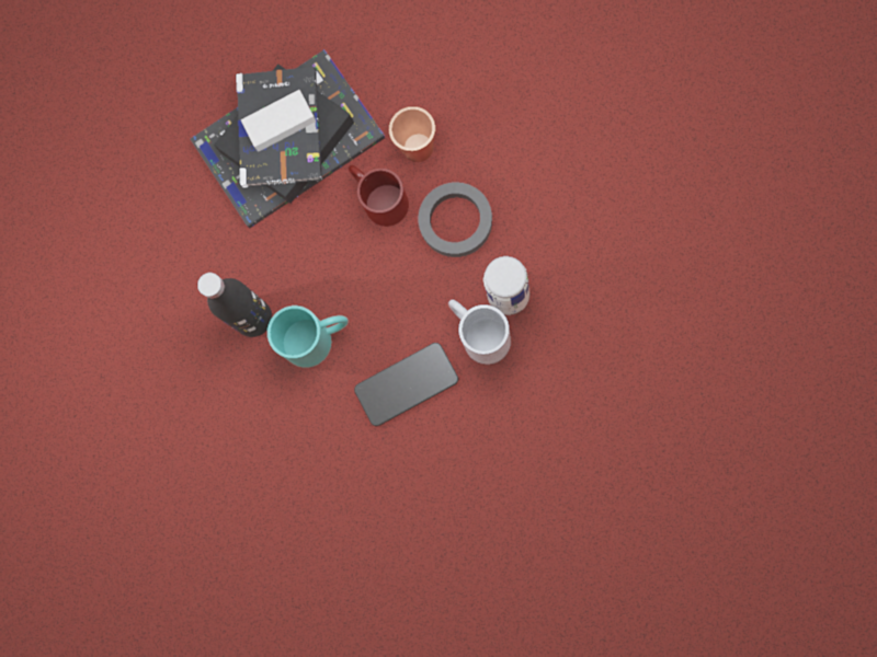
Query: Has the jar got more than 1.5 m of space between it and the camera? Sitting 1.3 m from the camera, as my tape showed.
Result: No
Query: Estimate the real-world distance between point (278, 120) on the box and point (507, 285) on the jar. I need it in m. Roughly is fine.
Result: 0.3 m
